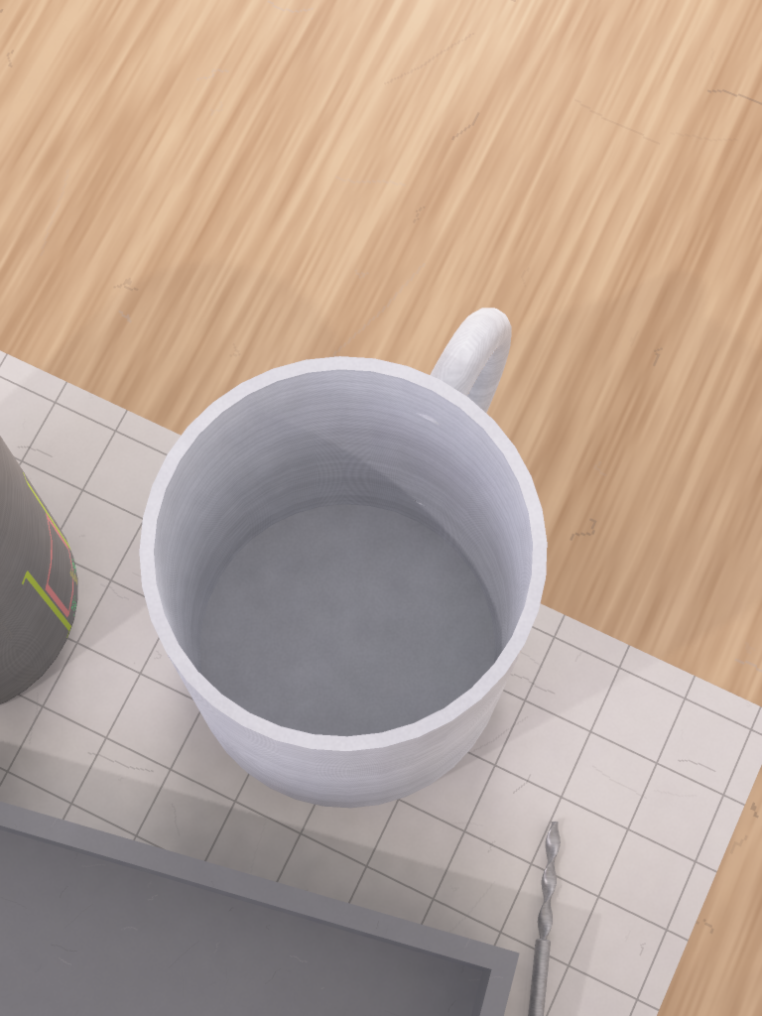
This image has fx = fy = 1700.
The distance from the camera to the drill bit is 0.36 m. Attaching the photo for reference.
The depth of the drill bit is 0.36 m.
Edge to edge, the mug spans 0.069 m.
